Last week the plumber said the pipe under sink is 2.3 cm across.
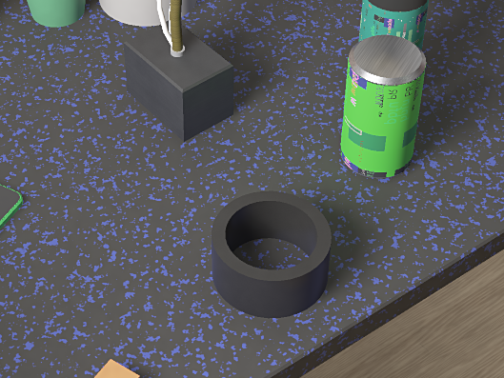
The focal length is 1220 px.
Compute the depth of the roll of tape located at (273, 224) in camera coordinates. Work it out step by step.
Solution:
True span ~ 9.5 cm
Opposite edges: (211, 254), (329, 254)
Span in the image = 329 - 211 = 118 px
Distance = focal length * true span / span in the image = 1220 * 9.5 / 118 = 98.2 cm
